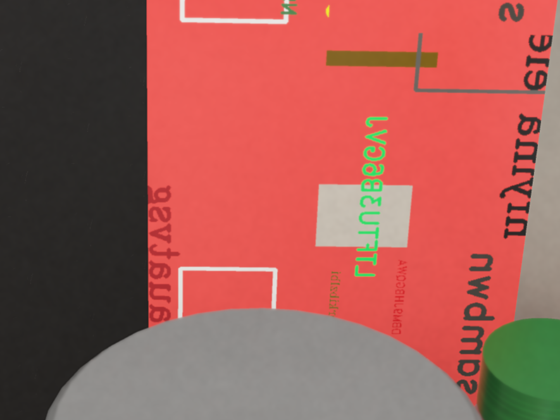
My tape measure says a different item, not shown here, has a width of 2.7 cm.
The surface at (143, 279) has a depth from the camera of 116.9 cm.
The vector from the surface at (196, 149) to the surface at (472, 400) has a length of 11.1 cm.
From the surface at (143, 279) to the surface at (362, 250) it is 75.8 cm.
